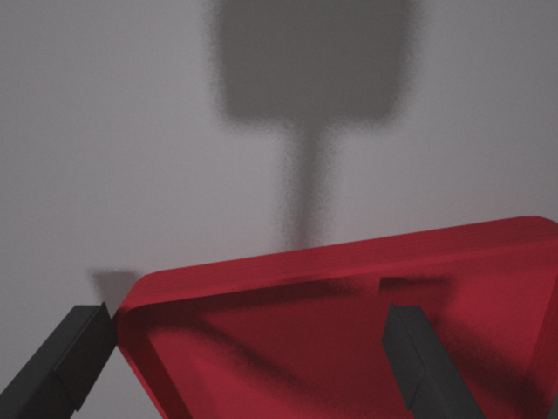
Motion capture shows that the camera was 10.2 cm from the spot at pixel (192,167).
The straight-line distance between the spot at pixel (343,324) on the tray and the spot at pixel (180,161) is 10 cm.
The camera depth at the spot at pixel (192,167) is 10.2 cm.
